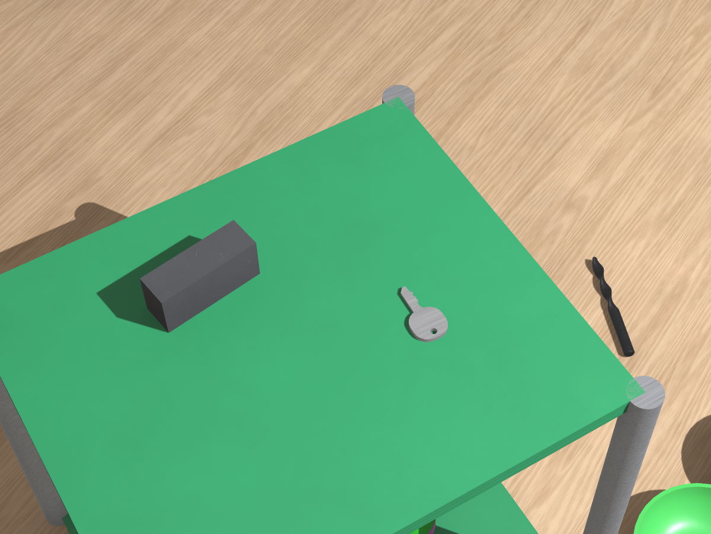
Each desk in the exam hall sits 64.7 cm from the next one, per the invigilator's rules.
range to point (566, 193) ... 120.4 cm
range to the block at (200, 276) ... 74.5 cm
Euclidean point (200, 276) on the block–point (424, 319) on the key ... 13.2 cm
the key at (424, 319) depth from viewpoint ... 75.8 cm
